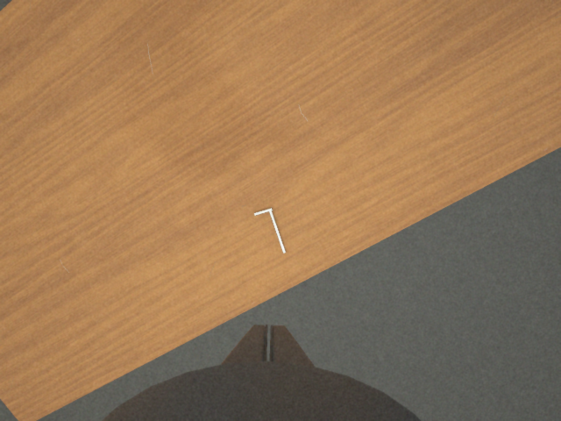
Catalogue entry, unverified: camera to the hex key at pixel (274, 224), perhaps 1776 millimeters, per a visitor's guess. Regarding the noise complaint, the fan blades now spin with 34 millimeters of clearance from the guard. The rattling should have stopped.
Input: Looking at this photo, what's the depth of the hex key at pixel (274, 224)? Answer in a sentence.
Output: It's about 339 millimeters away.
